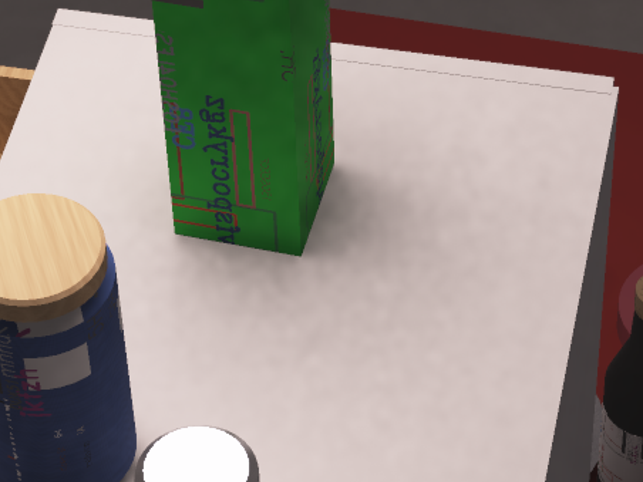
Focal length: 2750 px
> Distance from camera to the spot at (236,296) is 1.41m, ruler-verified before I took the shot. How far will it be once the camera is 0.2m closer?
It works out to 1.21m.
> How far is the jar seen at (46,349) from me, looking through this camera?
That's 1.23m.
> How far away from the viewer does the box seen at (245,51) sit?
It's 1.32m away.
